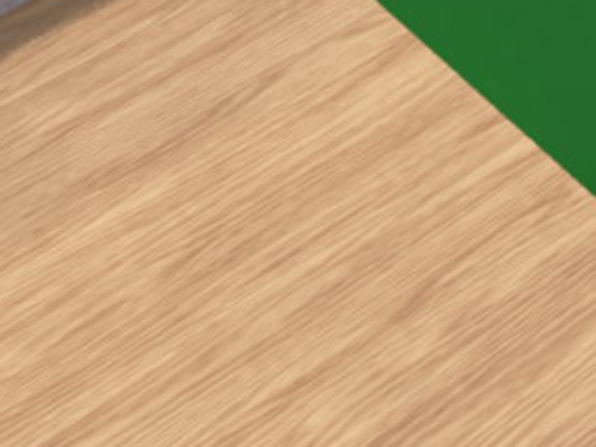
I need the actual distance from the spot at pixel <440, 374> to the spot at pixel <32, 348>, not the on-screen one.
~215 millimetres

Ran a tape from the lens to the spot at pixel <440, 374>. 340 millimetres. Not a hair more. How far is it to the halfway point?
170 millimetres

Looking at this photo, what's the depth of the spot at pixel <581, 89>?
~1355 millimetres

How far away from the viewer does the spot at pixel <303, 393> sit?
~350 millimetres

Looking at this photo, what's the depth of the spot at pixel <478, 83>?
~1413 millimetres

